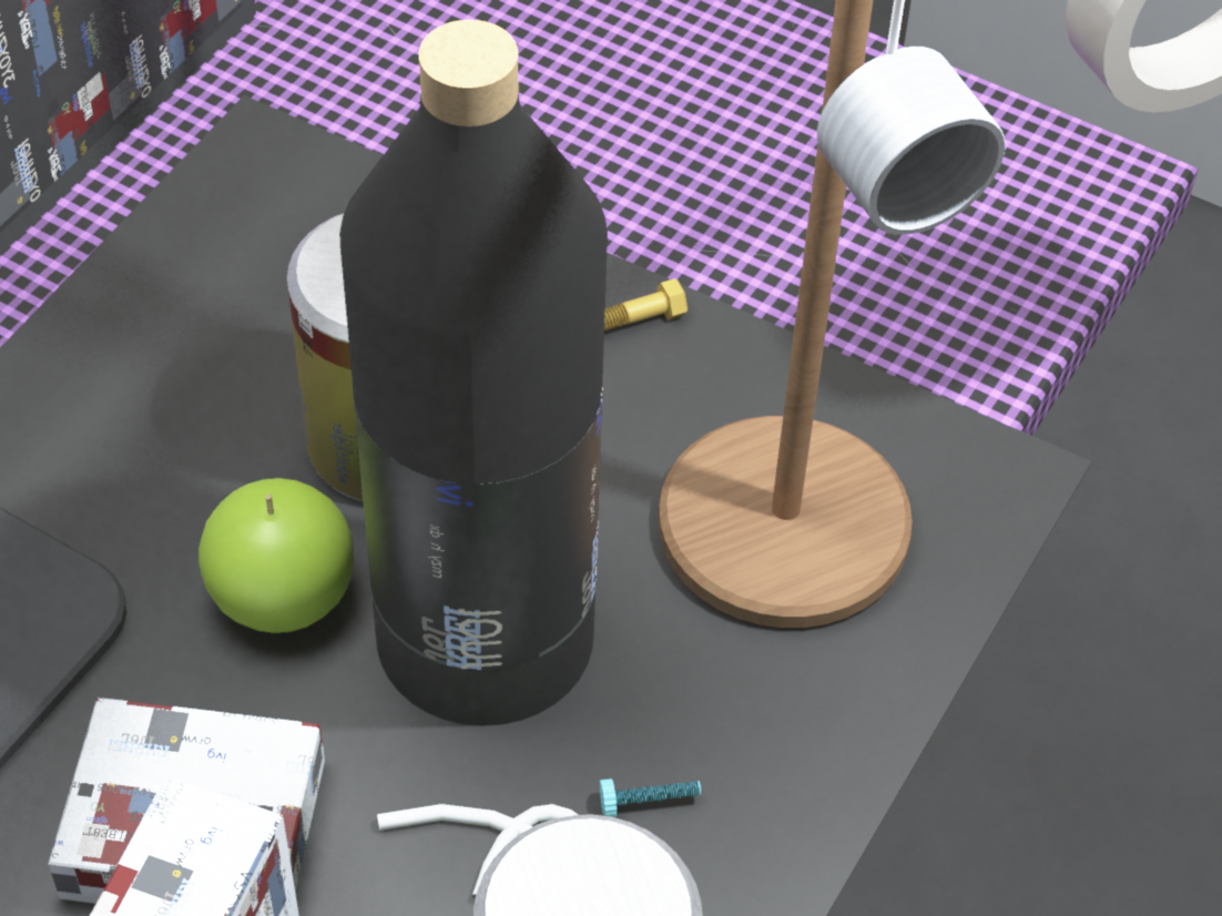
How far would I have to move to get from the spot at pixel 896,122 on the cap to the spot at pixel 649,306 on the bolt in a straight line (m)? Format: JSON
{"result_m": 0.45}
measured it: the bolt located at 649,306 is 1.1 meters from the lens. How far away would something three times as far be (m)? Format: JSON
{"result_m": 3.3}
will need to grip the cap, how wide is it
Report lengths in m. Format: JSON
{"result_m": 0.04}
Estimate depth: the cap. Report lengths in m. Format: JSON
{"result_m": 0.641}
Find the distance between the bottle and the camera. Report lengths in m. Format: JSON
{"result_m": 0.813}
